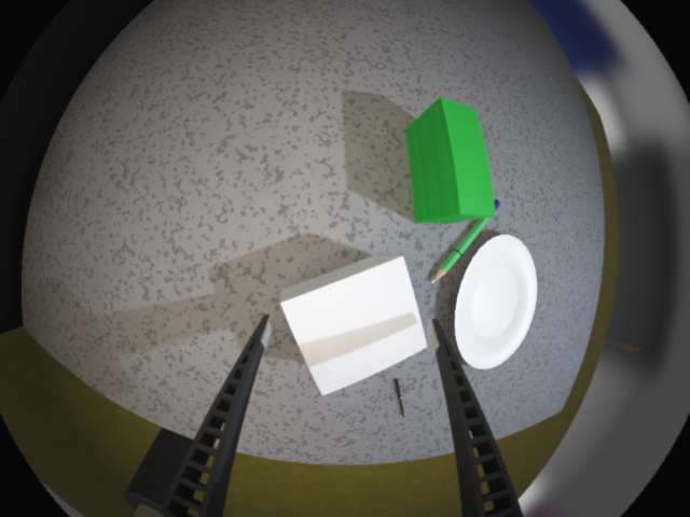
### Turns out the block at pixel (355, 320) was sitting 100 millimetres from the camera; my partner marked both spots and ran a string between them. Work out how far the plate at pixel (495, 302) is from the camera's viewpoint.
164 millimetres

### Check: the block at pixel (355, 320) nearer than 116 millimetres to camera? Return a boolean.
True

